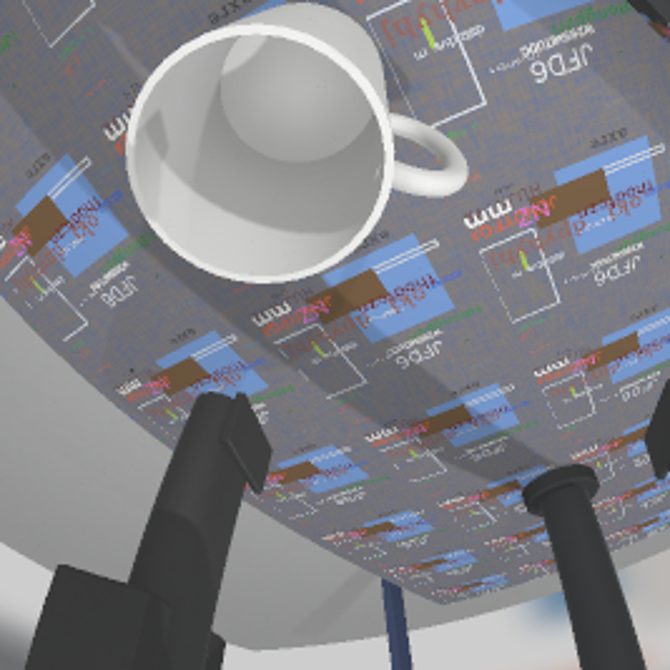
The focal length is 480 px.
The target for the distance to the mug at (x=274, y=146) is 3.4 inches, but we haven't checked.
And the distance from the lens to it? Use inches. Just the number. 9.7
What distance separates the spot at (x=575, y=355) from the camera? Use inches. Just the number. 13.8
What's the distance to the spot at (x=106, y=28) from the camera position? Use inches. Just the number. 8.1
